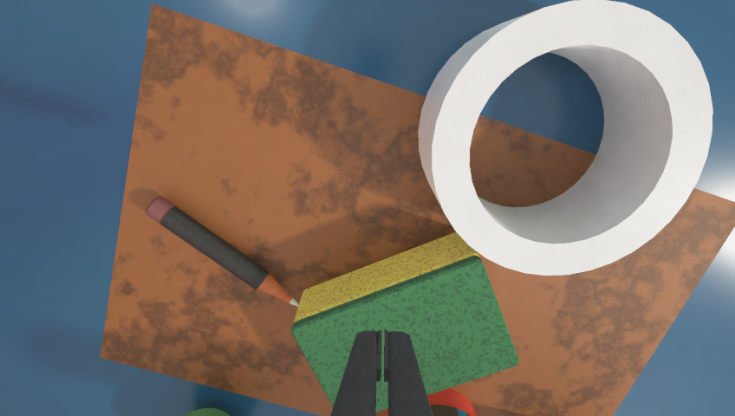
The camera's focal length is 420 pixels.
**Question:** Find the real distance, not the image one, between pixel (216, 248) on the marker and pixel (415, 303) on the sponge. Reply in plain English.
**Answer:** Between pixel (216, 248) on the marker and pixel (415, 303) on the sponge, the distance is 104 mm.

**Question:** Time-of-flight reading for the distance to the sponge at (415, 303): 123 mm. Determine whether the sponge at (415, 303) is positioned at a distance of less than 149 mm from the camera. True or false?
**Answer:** true

